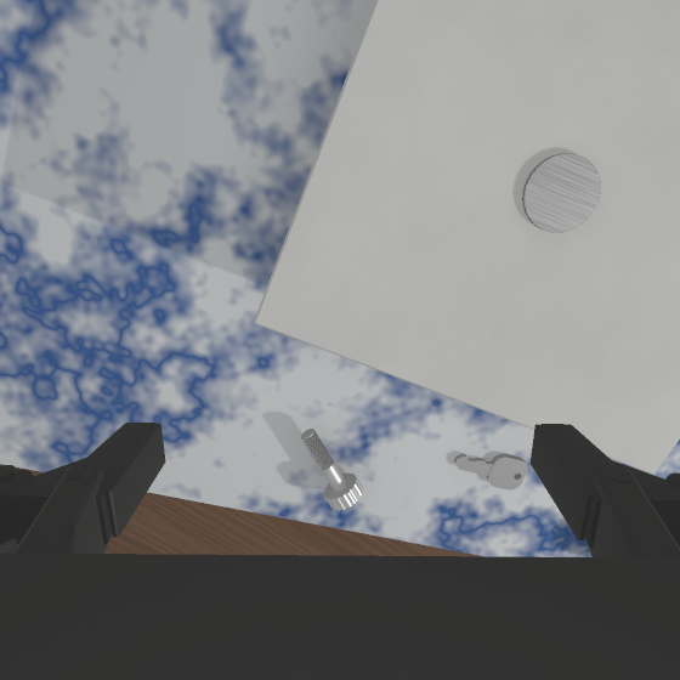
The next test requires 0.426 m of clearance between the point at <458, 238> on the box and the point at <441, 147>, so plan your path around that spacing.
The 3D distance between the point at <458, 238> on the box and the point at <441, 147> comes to 0.03 m.
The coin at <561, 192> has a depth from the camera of 0.17 m.
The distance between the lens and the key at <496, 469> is 0.272 m.
